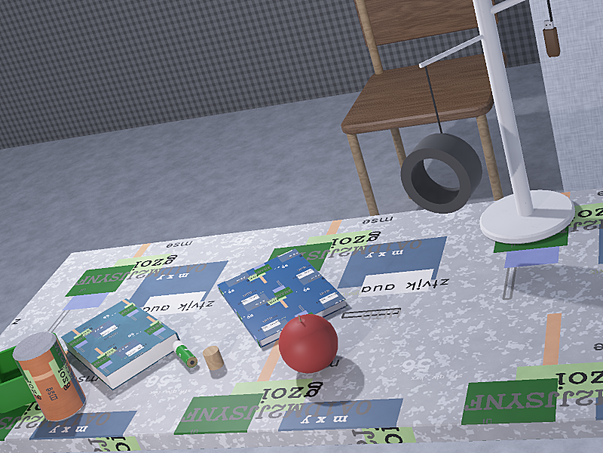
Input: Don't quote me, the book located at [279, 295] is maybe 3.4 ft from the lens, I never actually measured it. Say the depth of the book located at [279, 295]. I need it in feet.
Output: 4.9
